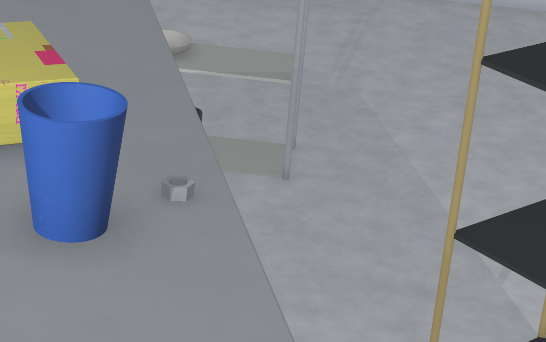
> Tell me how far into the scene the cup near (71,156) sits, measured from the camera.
Roughly 772 mm.
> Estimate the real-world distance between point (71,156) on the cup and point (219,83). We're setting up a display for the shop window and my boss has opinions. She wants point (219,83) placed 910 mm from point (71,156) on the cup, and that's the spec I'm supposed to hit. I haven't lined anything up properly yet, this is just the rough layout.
About 2439 mm, straight-line.
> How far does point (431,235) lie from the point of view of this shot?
Roughly 2547 mm.
